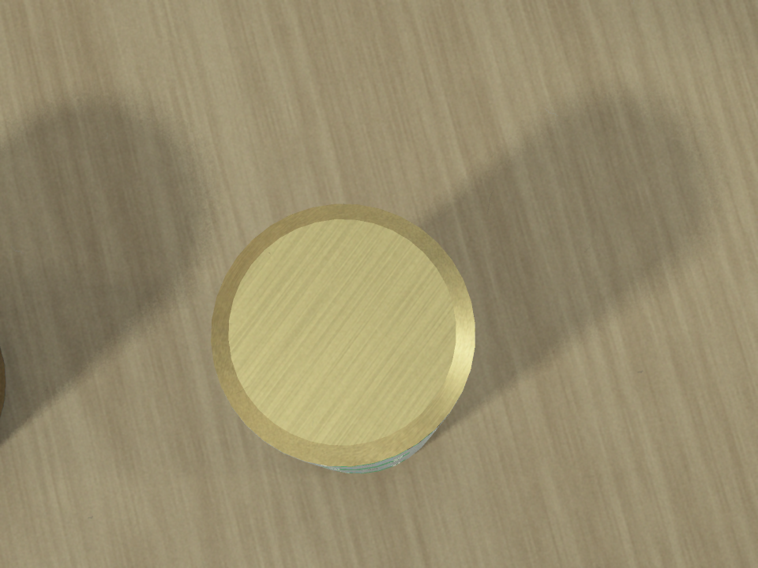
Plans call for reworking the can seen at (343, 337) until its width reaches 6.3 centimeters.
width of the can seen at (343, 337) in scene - 5.3 centimeters.
